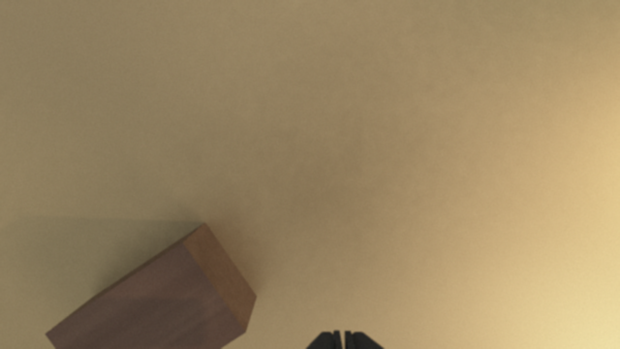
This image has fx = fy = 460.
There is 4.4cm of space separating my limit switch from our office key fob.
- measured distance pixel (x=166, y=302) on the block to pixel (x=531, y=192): 12.1cm
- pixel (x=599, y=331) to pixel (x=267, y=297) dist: 11.5cm
